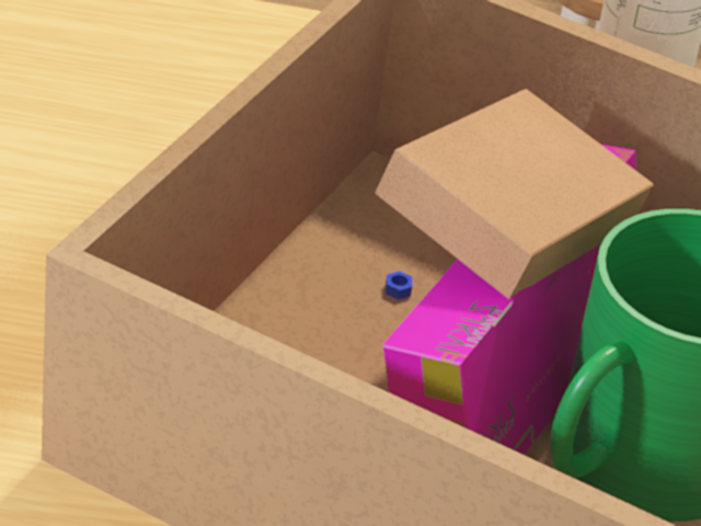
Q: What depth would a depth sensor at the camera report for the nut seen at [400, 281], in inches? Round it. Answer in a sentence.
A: Relative to the camera, the nut seen at [400, 281] sits at a depth of 43 in.
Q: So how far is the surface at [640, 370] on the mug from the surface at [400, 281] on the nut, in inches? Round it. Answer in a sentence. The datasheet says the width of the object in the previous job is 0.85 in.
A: Measured point to point, the surface at [640, 370] on the mug and the surface at [400, 281] on the nut are 7 in apart.
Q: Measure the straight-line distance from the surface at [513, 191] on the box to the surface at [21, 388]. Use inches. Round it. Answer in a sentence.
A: The vector from the surface at [513, 191] on the box to the surface at [21, 388] has a length of 10 in.
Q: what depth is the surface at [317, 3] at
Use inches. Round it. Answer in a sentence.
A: The distance between the lens and the surface at [317, 3] is 115 in.
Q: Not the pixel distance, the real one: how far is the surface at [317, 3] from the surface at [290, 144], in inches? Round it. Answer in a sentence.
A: The segment joining the surface at [317, 3] and the surface at [290, 144] has a length of 74 in.
